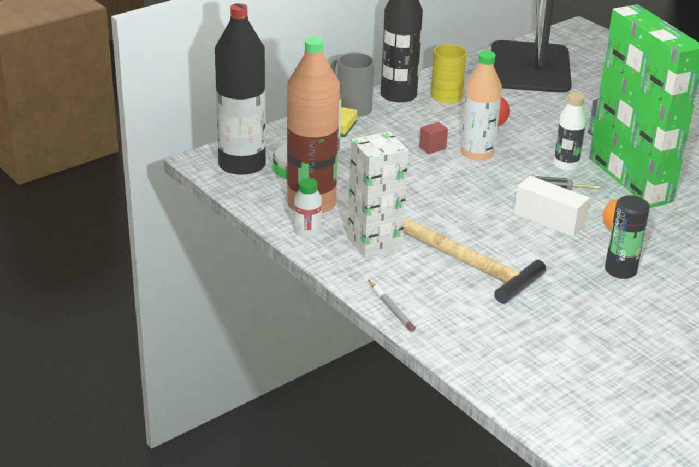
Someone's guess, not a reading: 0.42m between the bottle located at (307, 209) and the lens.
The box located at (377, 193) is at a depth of 1.99m.
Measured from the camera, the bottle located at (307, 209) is 2.07m away.
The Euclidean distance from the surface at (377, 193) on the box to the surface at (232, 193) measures 0.33m.
